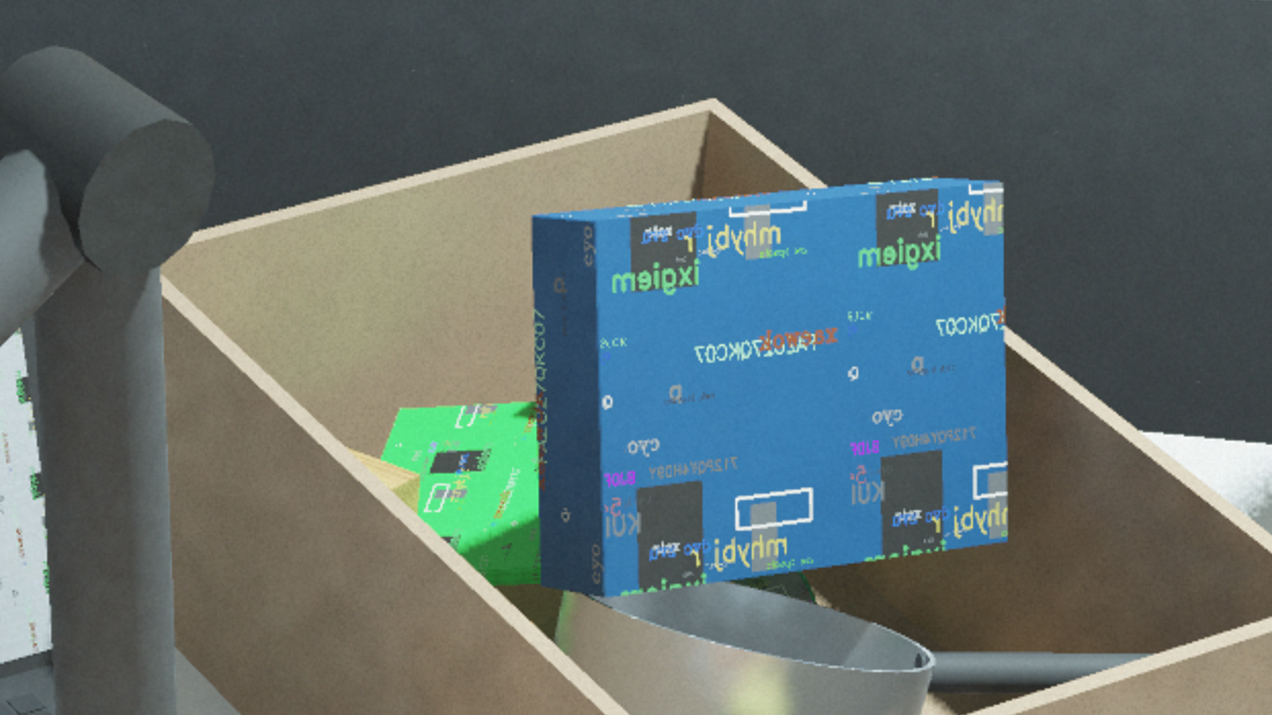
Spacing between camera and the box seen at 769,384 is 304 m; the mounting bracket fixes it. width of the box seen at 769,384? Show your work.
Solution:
304 m can't be right, so I'll go by the picture.
Depth ≈ 303.8 cm
Endpoints: (754, 196), (789, 569)
Size in the image = sqrt((789 - 754)^2 + (569 - 196)^2) = 375 px
Focal length ≈ 5770 px
Physical size = depth * size in the image / focal length = 303.8 * 375 / 5770 = 19.7 cm
